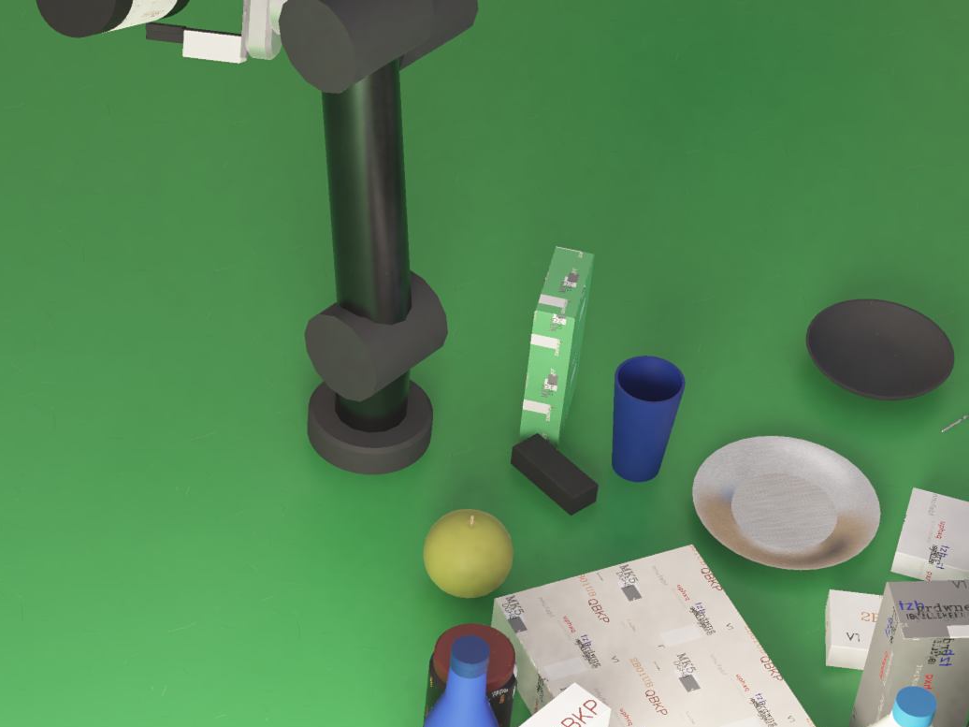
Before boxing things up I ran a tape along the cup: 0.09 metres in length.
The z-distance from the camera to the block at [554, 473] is 1.94 metres.
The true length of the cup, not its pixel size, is 0.09 metres.
